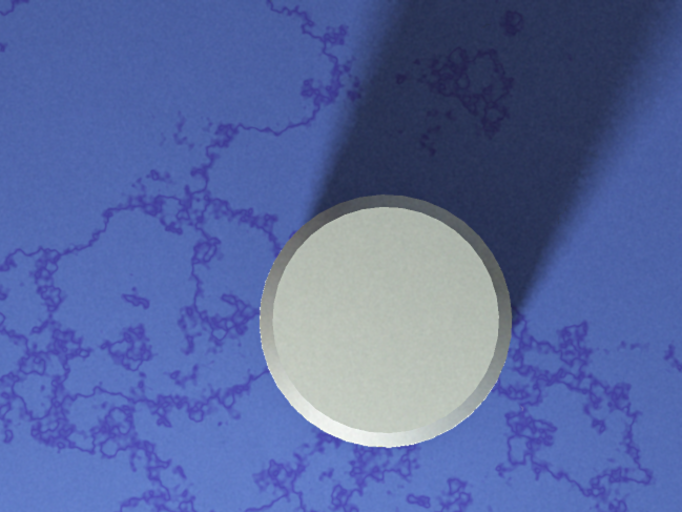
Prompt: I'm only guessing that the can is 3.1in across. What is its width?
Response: ~2.9in

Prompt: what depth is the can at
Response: ~27.5in

